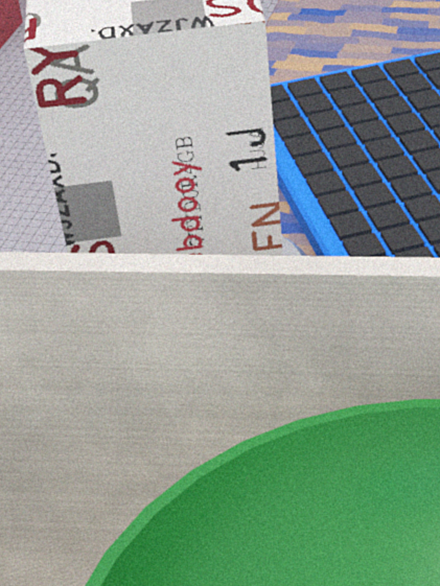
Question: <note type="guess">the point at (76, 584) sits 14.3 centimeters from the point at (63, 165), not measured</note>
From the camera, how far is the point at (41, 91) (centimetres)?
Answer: 35

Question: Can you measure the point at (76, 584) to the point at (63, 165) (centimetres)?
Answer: 14

